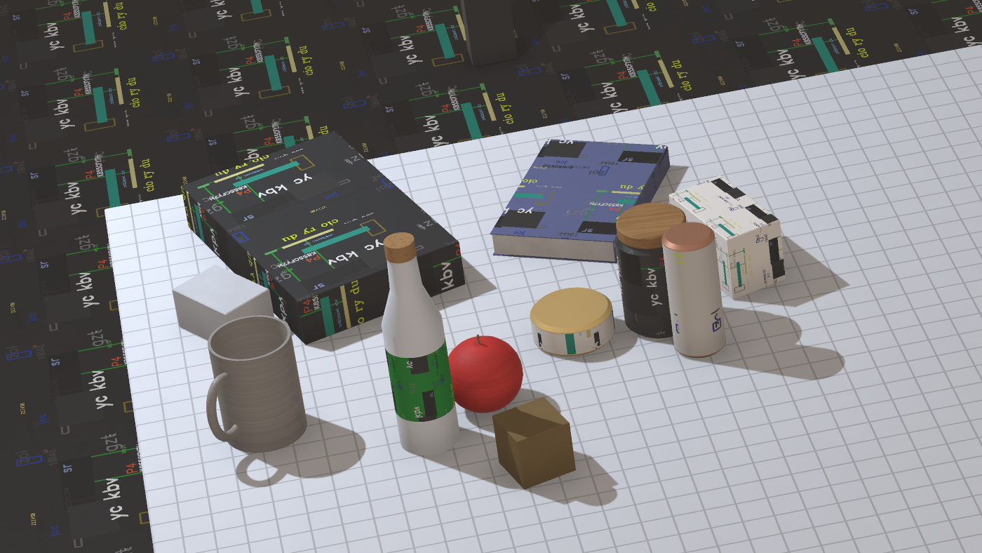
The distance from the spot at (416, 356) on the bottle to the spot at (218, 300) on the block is 0.35 meters.
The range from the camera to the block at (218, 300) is 3.93 meters.
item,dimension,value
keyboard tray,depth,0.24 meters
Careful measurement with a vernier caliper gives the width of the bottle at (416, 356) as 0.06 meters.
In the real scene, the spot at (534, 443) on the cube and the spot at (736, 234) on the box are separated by 0.38 meters, point to point.
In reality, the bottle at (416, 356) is 0.06 meters wide.
